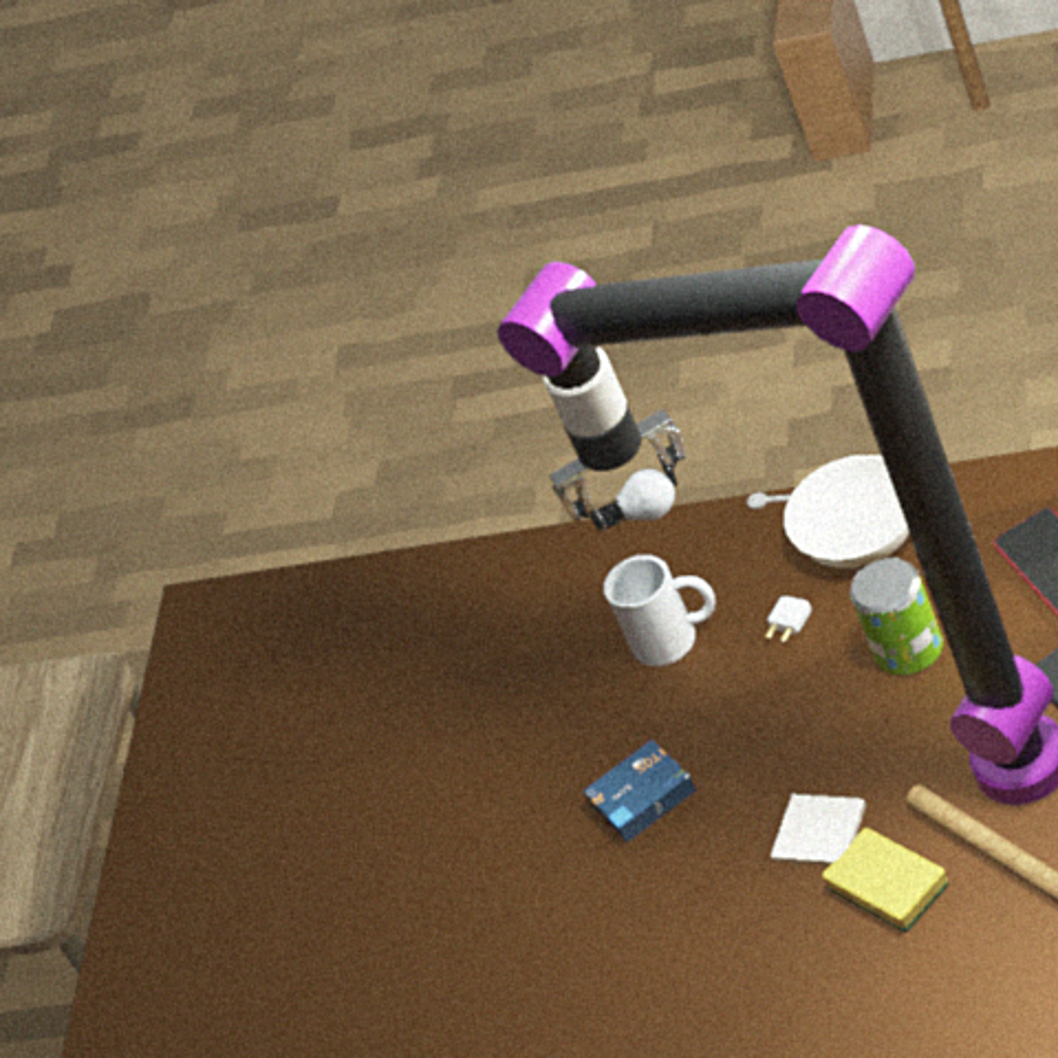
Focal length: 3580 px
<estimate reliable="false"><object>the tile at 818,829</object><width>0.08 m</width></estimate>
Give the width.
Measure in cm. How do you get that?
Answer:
Depth: about 364.8 cm
Edge pixels: (783, 827), (853, 833)
Size in pixels = sqrt((853 - 783)^2 + (833 - 827)^2) = 70 px
Real size = depth * size in pixels / focal length = 364.8 * 70 / 3580 = 7.1 cm
